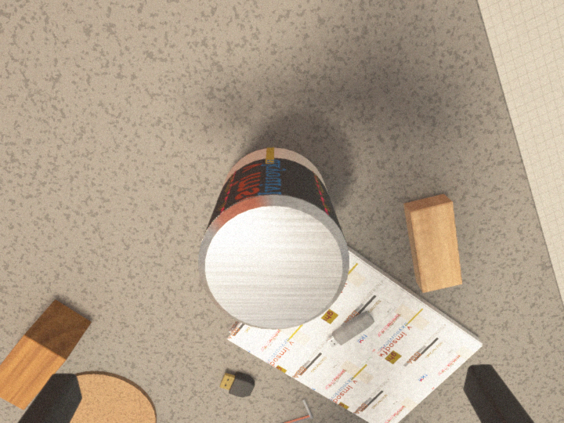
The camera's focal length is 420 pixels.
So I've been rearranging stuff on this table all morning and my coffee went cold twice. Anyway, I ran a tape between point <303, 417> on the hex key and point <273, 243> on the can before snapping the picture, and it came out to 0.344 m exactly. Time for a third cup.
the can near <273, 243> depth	0.273 m
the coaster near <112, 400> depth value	0.505 m
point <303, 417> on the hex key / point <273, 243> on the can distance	0.344 m
